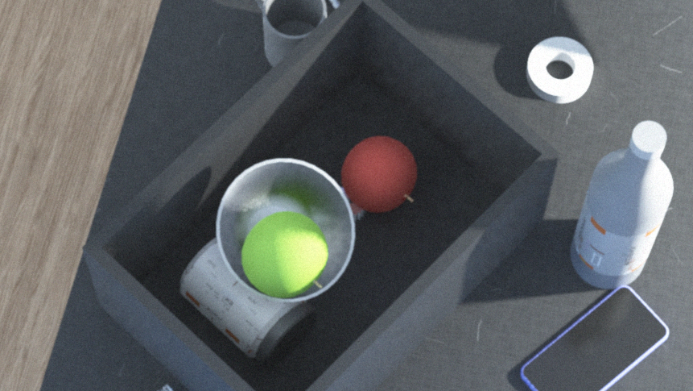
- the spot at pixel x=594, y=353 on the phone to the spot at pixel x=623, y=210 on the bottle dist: 0.21 m
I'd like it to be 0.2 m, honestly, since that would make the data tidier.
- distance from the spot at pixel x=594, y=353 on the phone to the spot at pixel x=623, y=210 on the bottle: 0.21 m
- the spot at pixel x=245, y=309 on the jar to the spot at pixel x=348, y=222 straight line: 0.13 m
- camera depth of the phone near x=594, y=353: 2.1 m
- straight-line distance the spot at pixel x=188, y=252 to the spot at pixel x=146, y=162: 0.11 m
